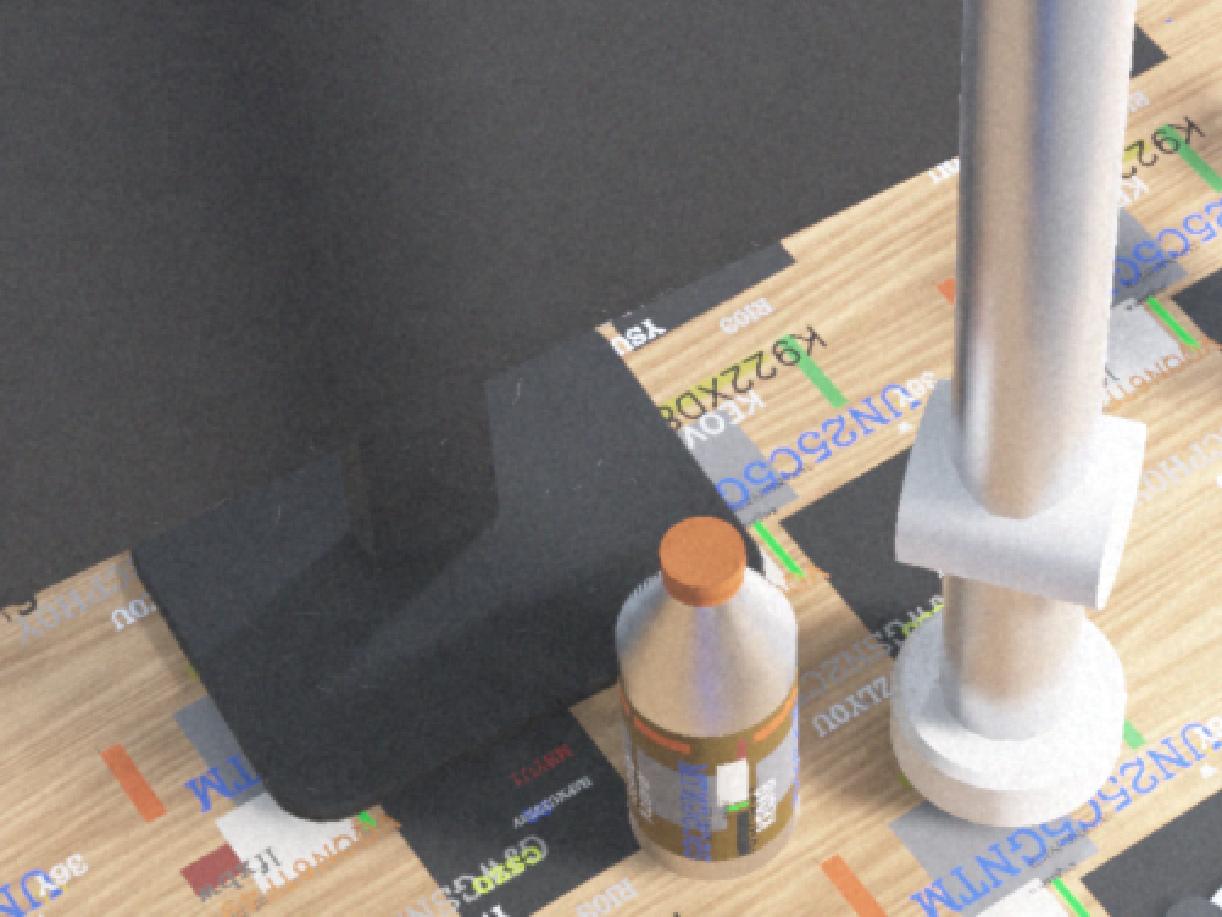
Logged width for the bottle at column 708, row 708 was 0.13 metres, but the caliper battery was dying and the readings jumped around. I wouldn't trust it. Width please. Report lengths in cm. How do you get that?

Depth ≈ 145.1 cm
Opposite edges: (620, 698), (796, 698)
Span in the image = 796 - 620 = 176 px
Focal length ≈ 3990 px
True span = depth · span in the image / focal length = 145.1 · 176 / 3990 = 6.4 cm
